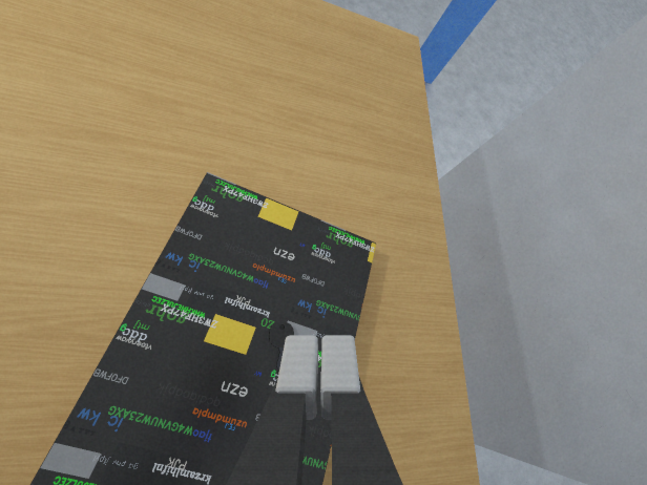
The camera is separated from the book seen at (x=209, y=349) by 21.2 cm.
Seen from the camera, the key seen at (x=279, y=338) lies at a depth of 22.6 cm.
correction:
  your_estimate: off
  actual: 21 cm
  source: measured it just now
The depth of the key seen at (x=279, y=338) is 21 cm.
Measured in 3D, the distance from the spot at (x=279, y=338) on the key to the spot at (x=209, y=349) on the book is 4.7 cm.
